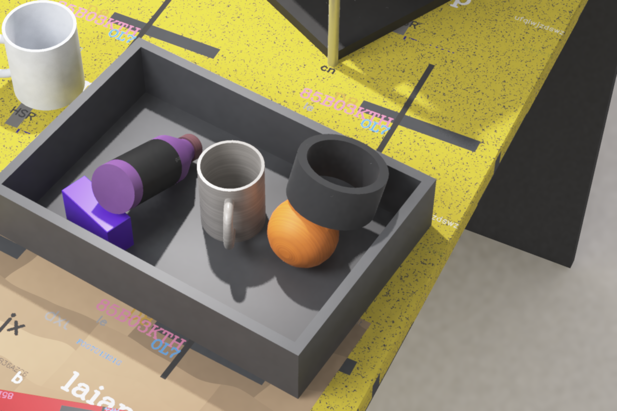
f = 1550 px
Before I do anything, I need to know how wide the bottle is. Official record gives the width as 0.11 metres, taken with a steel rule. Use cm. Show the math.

Actual size ~ 11.0 cm (from the question)
There's nothing to calculate: the width is 11.0 cm.
